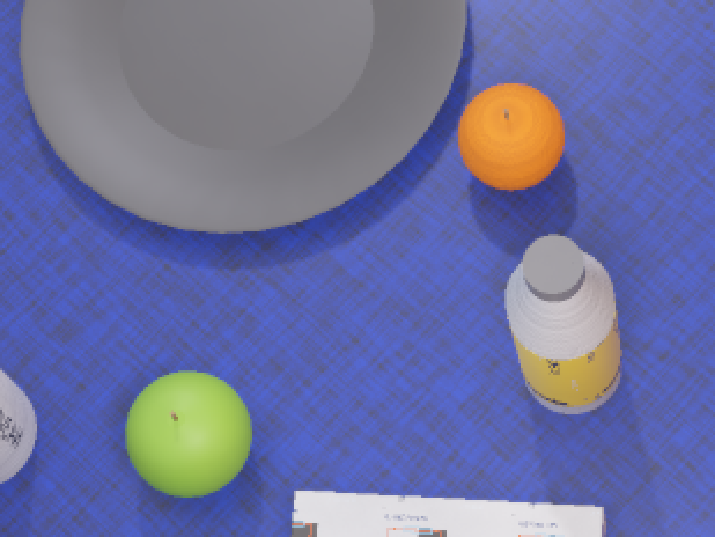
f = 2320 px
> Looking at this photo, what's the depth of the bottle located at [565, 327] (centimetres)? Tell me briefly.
Depth: 114.2 cm.
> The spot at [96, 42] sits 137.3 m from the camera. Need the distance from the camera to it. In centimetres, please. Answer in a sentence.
Roughly 137.3 cm. The 137.3 m figure must have the wrong number or unit.
